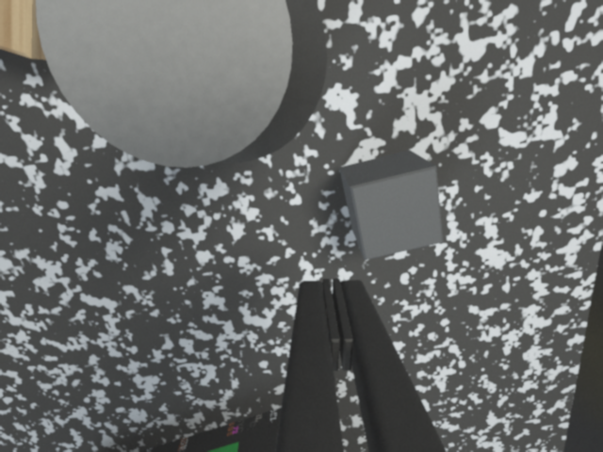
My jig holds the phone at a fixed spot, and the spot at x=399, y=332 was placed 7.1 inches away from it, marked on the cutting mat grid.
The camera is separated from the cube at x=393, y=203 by 4.7 inches.
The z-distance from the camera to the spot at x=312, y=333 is 2.7 inches.
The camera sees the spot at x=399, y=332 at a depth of 7.1 inches.
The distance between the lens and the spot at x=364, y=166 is 5.4 inches.
